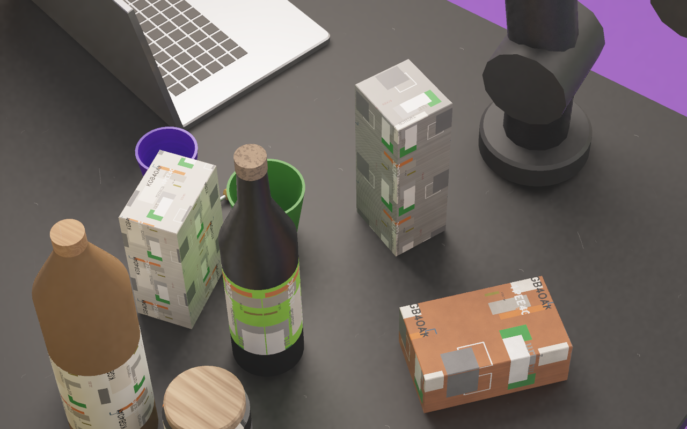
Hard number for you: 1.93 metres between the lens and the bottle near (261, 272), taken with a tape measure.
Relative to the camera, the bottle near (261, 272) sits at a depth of 1.93 metres.
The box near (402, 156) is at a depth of 2.08 metres.
